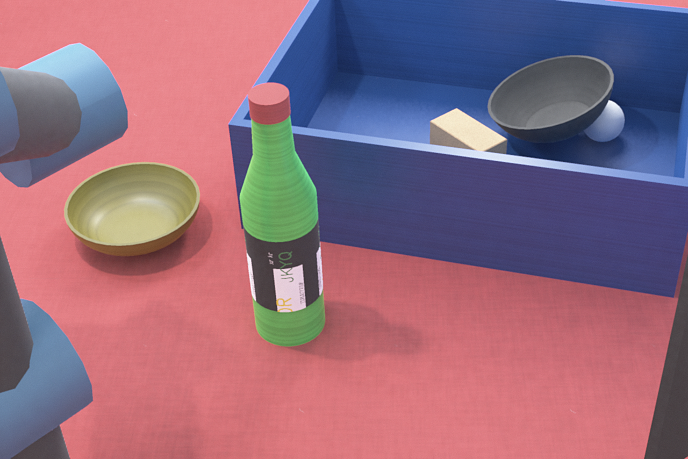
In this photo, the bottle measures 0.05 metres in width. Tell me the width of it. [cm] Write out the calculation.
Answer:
Real span ≈ 5.0 cm (given)
Answer: 5.0 cm
